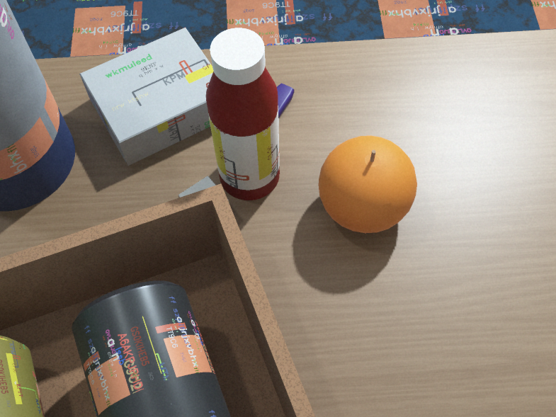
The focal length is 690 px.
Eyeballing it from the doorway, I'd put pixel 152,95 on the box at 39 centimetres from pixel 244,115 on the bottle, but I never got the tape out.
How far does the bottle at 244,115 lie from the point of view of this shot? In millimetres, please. 403 mm.
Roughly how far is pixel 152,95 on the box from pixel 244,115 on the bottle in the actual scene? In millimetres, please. 118 mm.
